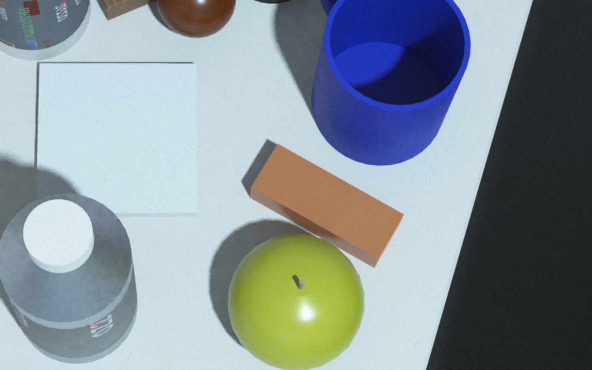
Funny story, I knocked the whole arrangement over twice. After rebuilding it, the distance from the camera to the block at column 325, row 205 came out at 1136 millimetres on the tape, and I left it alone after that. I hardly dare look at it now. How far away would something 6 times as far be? 6816 millimetres.
